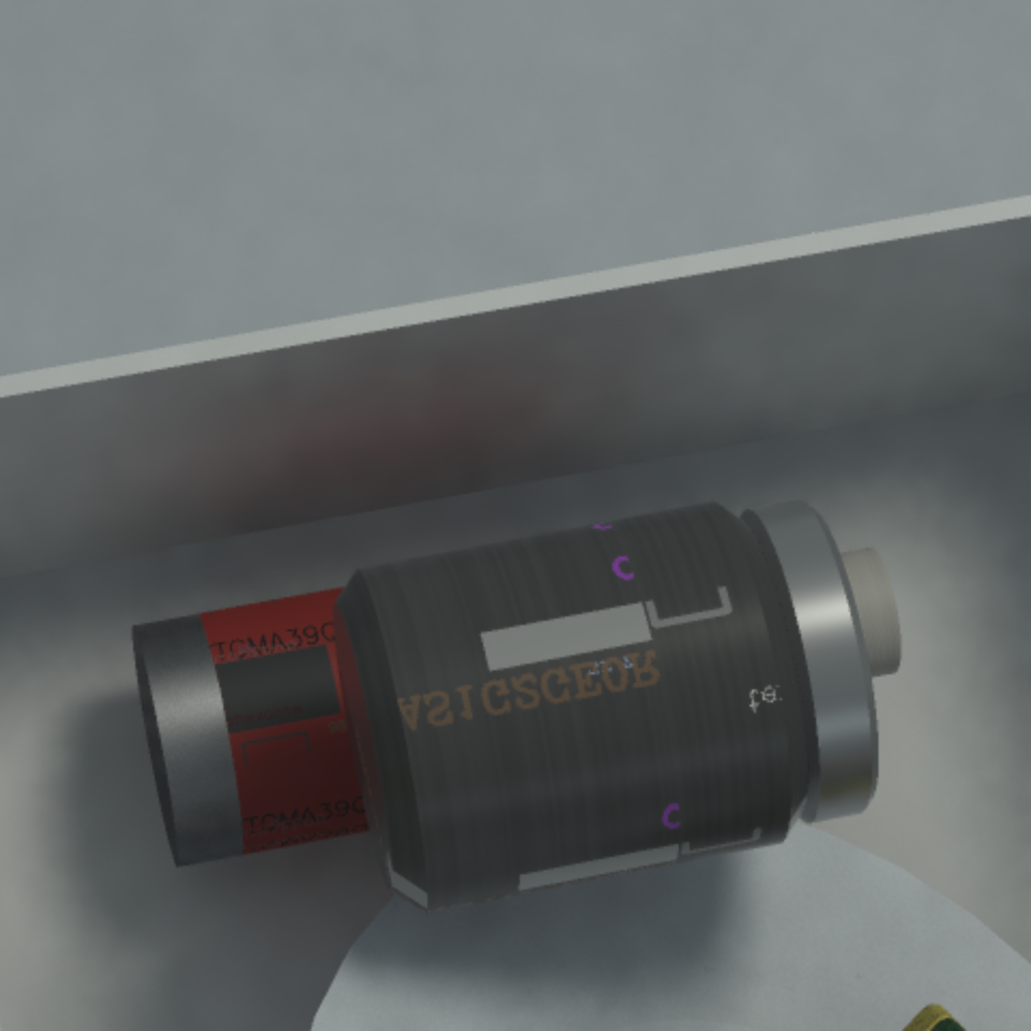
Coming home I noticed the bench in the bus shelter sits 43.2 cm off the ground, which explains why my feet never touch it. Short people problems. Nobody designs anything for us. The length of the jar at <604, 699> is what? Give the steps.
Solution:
Depth ≈ 84.8 cm
Edges: (354, 748), (864, 648)
Apparent size = √((864 - 354)² + (748 - 648)²) = 520 px
Focal length ≈ 4100 px
True size = depth × apparent size / focal length = 84.8 × 520 / 4100 = 10.8 cm
